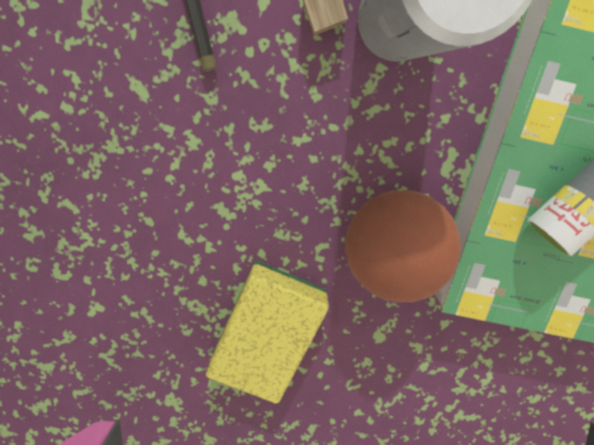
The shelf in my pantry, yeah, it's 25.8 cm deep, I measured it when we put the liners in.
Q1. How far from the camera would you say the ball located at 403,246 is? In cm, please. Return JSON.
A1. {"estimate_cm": 25.9}

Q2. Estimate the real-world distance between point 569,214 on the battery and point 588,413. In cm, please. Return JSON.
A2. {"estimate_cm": 22.3}

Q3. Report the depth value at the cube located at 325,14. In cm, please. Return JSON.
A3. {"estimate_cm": 26.8}

